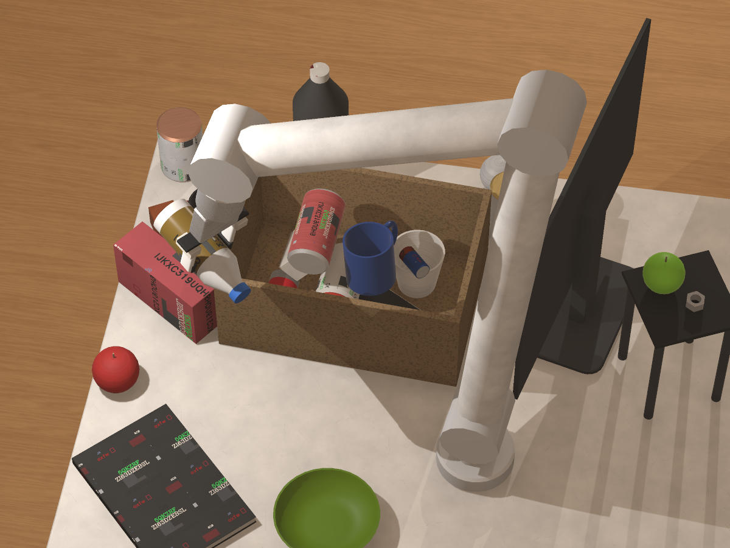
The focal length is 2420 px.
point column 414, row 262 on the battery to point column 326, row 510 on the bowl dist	0.42 metres.
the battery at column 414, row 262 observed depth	3.76 metres.
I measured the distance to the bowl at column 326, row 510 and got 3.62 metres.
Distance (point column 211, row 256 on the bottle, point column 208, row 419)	0.39 metres.
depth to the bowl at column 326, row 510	3.62 metres.
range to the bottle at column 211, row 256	3.42 metres.
